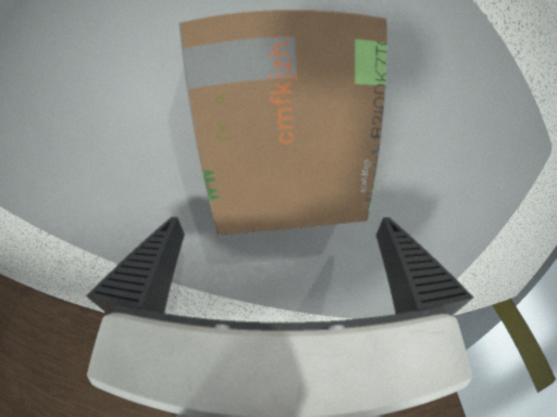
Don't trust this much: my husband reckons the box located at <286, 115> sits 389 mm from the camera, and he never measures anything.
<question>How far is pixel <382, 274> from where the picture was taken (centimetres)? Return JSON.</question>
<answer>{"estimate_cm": 18.3}</answer>
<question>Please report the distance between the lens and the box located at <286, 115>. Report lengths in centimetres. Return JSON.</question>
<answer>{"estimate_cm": 8.2}</answer>
